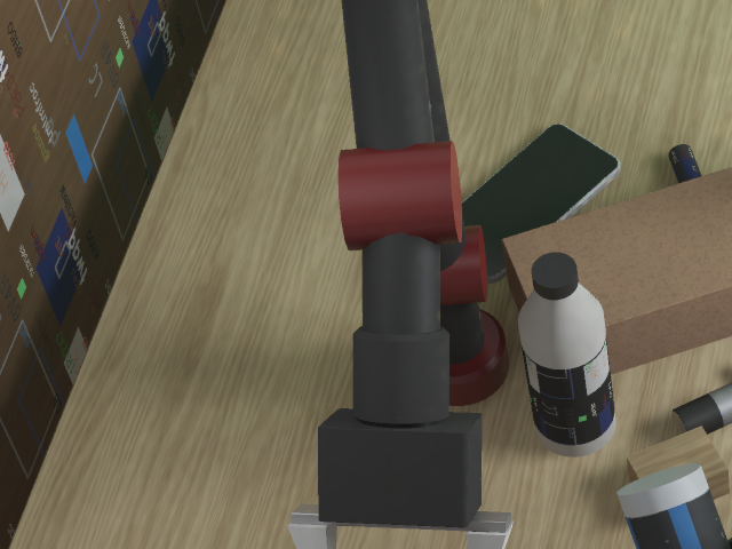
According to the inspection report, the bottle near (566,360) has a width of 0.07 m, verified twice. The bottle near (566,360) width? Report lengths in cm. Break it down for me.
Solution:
True size = 7.0 cm, as given
So the width is 7.0 cm.
